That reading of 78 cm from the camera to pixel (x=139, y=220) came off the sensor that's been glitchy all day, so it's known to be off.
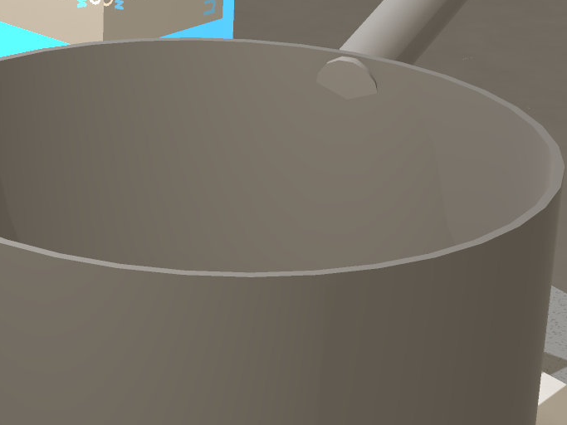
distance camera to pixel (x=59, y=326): 73.8 cm.
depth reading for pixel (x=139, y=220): 92.4 cm.
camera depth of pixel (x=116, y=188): 91.7 cm.
